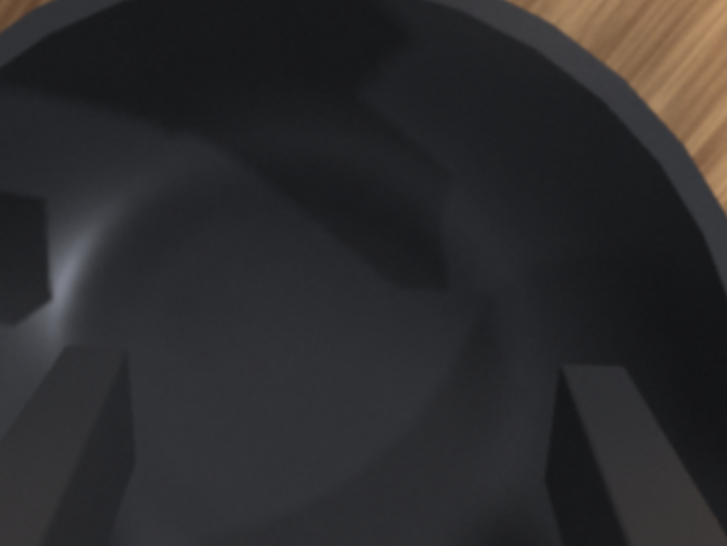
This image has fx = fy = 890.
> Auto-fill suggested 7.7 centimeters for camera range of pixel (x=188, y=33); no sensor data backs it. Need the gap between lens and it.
9.7 centimeters
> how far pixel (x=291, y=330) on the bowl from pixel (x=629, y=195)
4.8 centimeters
